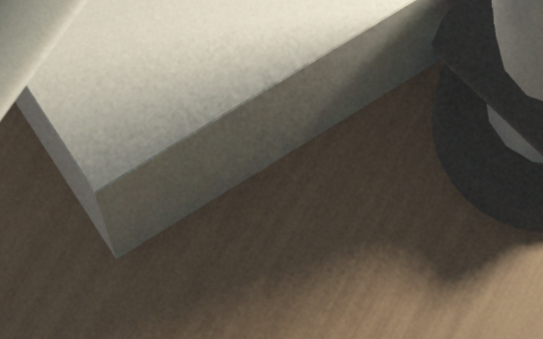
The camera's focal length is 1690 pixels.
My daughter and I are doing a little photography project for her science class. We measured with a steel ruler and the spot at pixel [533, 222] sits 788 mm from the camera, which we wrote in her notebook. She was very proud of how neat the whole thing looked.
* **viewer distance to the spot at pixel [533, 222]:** 788 mm
